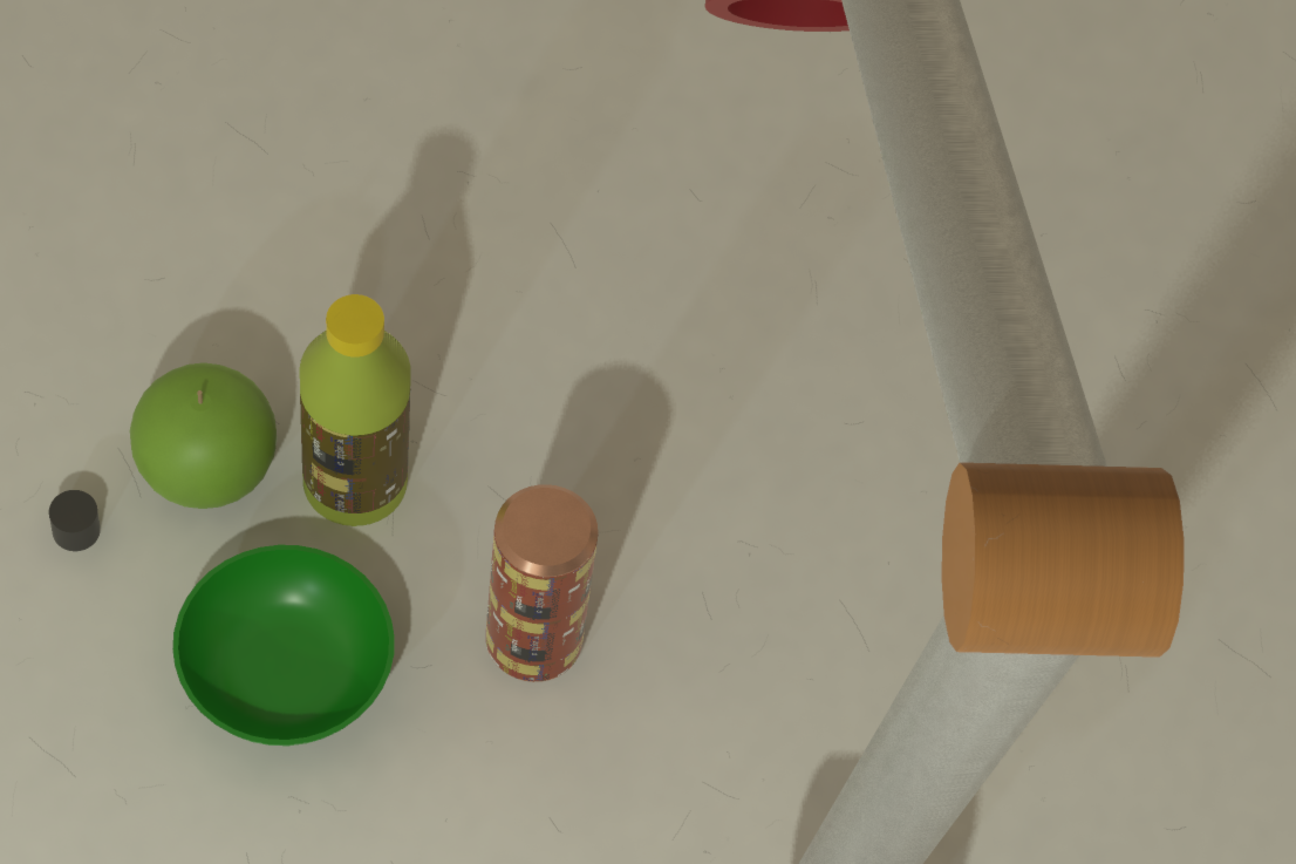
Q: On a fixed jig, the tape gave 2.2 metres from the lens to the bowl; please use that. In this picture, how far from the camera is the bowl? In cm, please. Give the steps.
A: Distance ≈ 220.0 cm (from the question)
Answer: 220.0 cm
